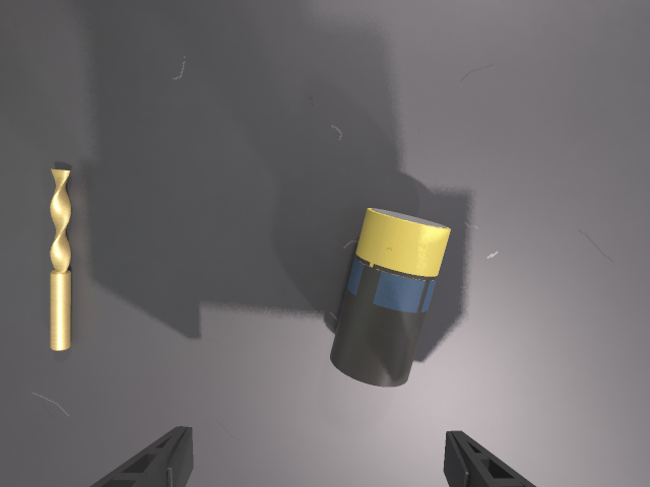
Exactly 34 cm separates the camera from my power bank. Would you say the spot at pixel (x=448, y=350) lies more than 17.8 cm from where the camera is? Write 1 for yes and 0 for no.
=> 0
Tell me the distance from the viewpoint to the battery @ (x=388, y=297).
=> Approximately 12.6 cm.
